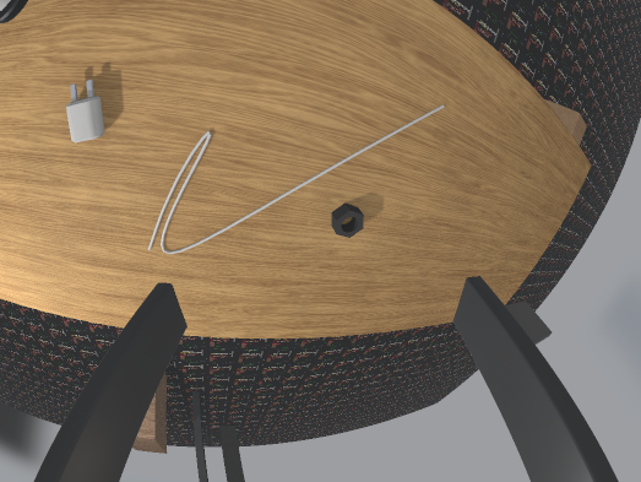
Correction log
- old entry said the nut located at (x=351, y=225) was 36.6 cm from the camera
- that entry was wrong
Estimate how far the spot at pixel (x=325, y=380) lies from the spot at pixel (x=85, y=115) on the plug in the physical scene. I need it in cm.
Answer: 242.4
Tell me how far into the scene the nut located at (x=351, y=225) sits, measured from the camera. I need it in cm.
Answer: 37.5
